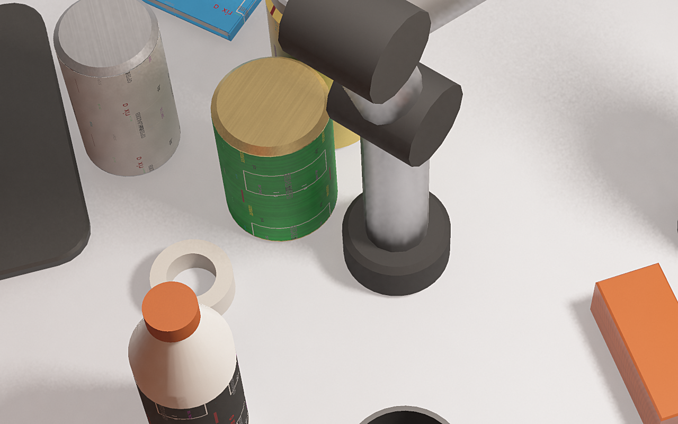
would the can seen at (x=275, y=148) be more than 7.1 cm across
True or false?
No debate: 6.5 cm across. false
